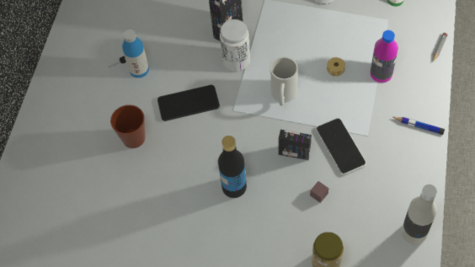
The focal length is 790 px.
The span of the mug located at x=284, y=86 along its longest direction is 12 cm.
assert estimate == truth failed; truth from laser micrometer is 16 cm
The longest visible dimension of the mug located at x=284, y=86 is 16 cm.
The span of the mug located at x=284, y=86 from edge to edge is 9 cm.
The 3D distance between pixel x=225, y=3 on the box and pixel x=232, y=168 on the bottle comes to 64 cm.
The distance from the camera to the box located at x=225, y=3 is 277 cm.
